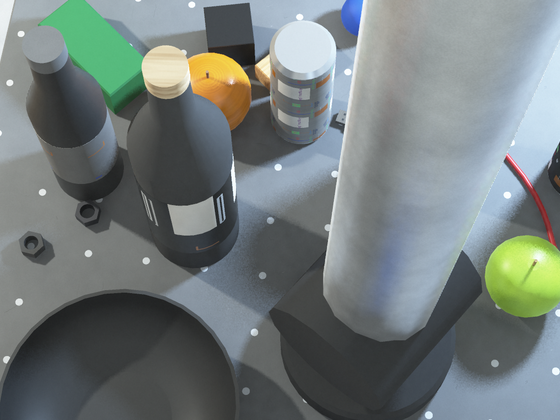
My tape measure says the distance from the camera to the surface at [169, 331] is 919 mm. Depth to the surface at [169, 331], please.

919 mm

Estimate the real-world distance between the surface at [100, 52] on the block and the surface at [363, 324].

352 mm

